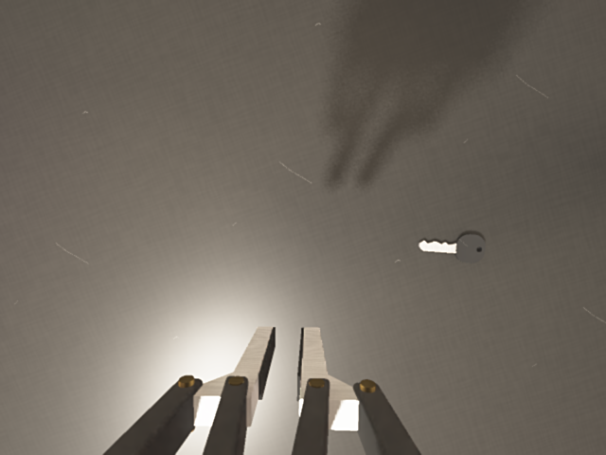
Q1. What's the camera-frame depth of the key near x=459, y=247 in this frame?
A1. 239 mm

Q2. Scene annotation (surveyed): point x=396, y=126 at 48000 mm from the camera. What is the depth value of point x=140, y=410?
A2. 256 mm

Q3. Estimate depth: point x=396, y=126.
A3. Roughly 235 mm. The 48000 mm figure must have the wrong number or unit.

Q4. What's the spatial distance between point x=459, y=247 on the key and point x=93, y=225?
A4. 269 mm

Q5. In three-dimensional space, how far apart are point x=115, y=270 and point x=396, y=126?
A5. 231 mm

